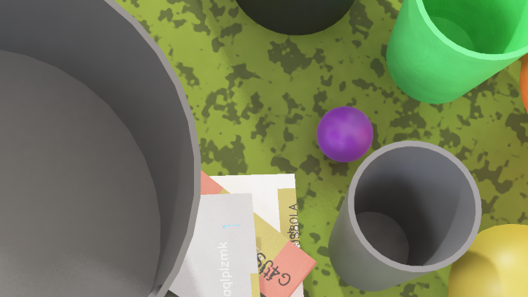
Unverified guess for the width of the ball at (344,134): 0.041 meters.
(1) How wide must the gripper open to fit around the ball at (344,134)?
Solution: 0.03 meters
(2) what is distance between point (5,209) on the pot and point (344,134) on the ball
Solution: 0.195 meters
